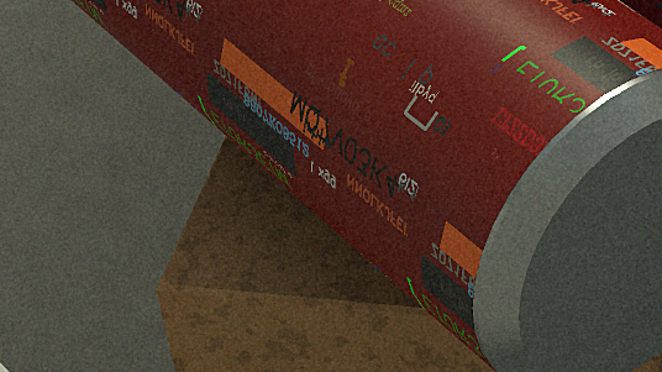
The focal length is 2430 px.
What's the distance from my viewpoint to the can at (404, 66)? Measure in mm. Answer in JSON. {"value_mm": 343}
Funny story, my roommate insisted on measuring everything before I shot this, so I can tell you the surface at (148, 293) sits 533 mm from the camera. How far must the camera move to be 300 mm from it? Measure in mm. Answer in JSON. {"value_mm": 233}
